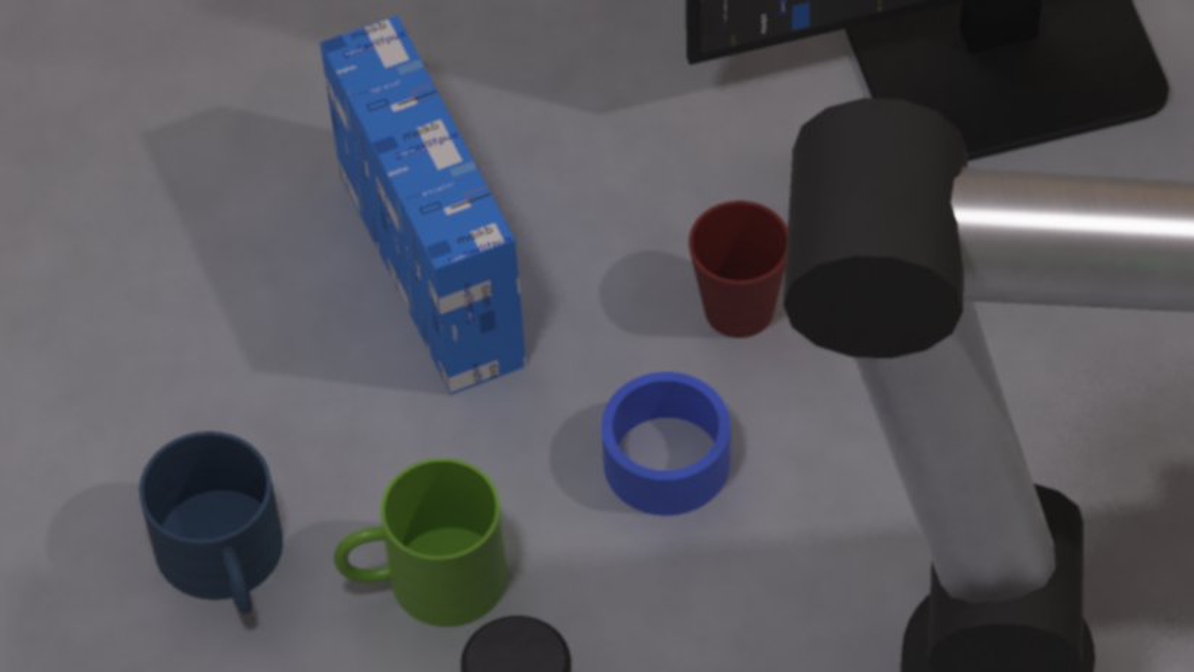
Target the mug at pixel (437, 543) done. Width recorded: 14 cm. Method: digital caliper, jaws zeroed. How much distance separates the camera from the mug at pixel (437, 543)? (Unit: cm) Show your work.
Actual size ≈ 14.0 cm (as stated)
Edge pixels: (380, 504), (506, 578)
Size in pixels = sqrt((506 - 380)^2 + (578 - 504)^2) = 146 px
Focal length ≈ 3660 px
Distance = focal length * actual size / size in pixels = 3660 * 14.0 / 146 = 351.0 cm
